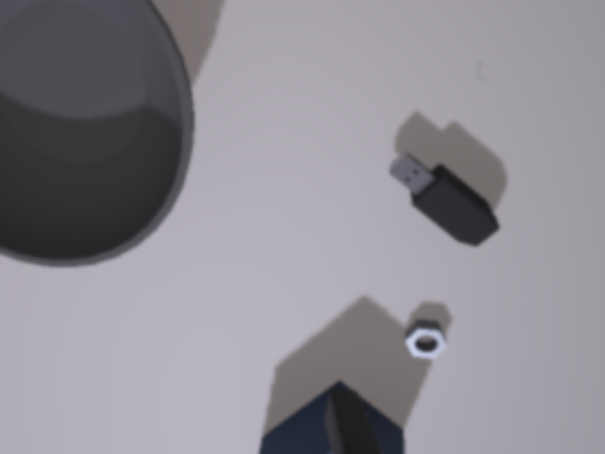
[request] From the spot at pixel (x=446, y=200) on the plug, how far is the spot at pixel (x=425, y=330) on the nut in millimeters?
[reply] 56 mm
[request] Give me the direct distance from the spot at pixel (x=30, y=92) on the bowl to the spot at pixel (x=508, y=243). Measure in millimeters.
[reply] 176 mm
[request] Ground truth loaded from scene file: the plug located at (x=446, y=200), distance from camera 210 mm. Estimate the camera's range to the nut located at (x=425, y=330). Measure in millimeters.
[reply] 242 mm
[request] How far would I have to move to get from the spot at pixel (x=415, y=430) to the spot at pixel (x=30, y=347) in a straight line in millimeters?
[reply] 178 mm
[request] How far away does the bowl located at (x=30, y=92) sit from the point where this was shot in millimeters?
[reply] 213 mm
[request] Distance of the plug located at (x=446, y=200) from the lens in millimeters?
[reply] 210 mm
